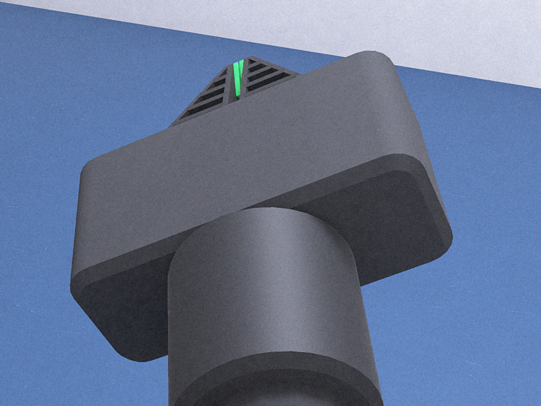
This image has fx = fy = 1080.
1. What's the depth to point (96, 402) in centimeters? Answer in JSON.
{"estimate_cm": 156.9}
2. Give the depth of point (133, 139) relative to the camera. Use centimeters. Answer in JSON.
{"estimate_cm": 224.8}
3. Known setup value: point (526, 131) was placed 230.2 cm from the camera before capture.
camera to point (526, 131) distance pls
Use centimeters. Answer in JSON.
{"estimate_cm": 230.2}
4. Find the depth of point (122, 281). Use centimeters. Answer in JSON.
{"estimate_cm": 32.5}
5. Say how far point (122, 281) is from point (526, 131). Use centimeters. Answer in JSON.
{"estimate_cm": 207.1}
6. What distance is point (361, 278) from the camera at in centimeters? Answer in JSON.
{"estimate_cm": 33.1}
